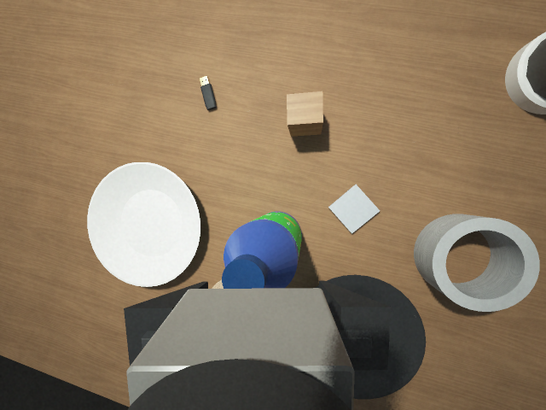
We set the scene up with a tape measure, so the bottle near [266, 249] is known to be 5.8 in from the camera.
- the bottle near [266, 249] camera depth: 5.8 in
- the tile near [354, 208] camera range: 9.8 in
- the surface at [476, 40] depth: 9 in
